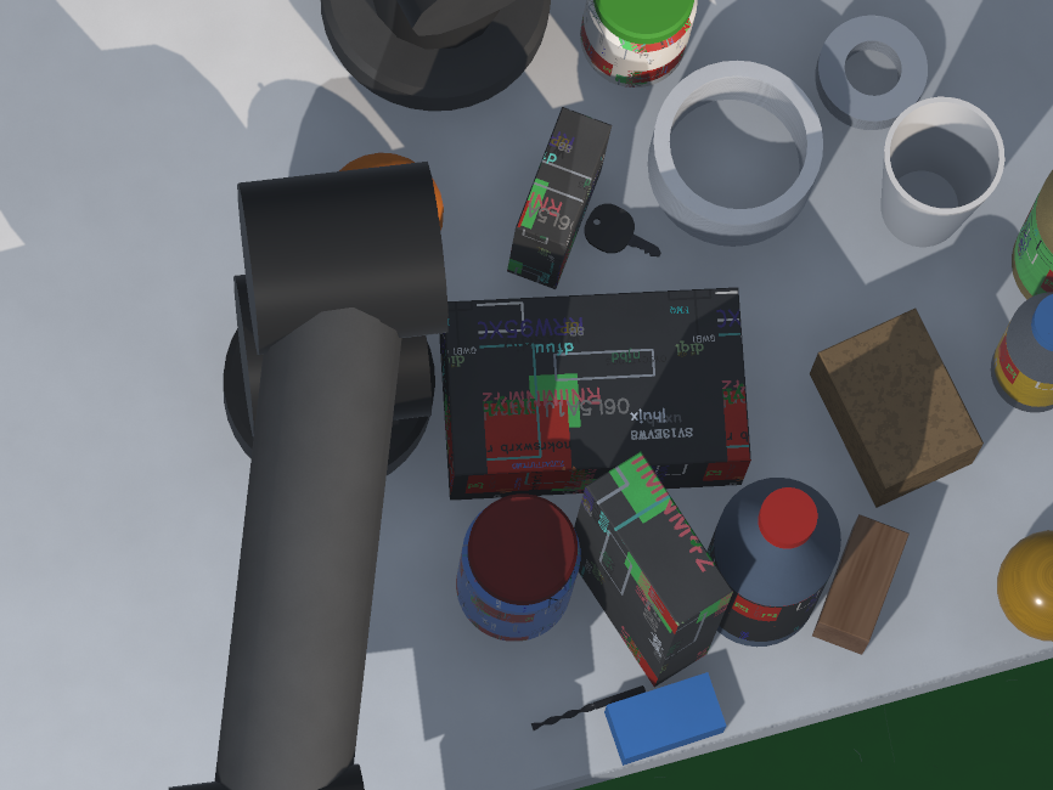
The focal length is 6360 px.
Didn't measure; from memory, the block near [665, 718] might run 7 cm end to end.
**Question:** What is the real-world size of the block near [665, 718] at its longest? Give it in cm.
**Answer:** 6 cm

